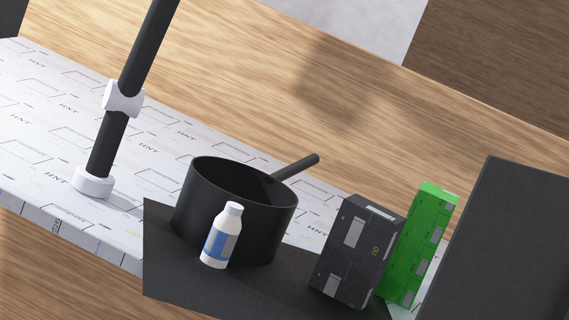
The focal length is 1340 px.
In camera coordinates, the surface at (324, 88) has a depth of 2.91 m.
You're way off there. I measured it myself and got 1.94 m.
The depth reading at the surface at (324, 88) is 1.94 m.
